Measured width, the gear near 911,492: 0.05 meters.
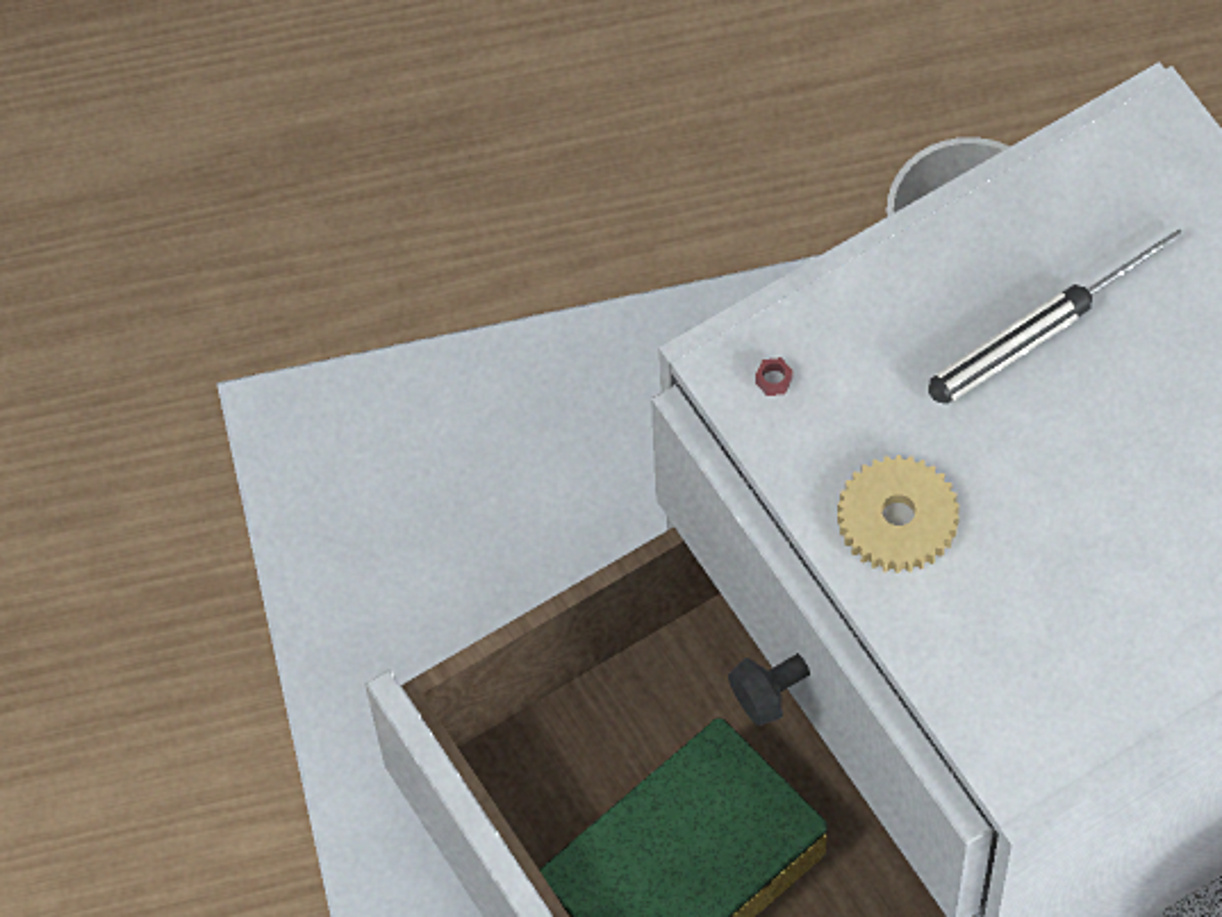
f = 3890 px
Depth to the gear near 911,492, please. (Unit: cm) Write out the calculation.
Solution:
Physical span = 5.0 cm, as given
Edges: (838, 514), (959, 514)
Span in pixels = 959 − 838 = 121 px
Depth = focal length × physical span ÷ span in pixels = 3890 × 5.0 ÷ 121 = 160.7 cm
